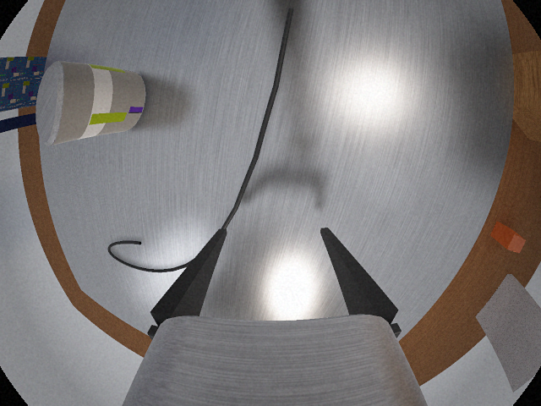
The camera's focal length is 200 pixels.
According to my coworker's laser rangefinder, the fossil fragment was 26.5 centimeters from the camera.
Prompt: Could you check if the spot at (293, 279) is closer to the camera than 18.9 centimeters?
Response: No

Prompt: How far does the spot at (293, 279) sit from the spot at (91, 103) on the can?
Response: approx 27.6 centimeters

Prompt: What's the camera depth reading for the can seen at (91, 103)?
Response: About 9.8 centimeters.

